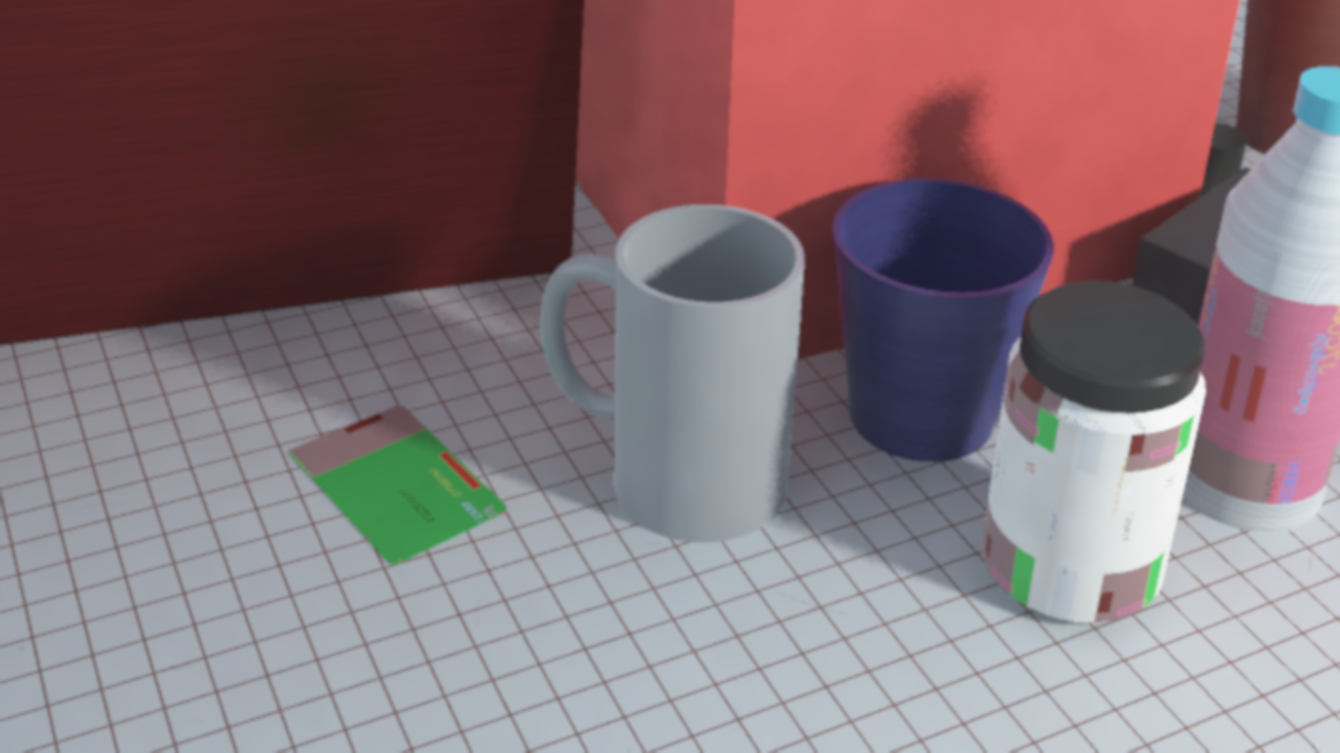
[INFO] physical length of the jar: 12.7 cm
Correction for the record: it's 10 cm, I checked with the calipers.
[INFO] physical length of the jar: 10 cm
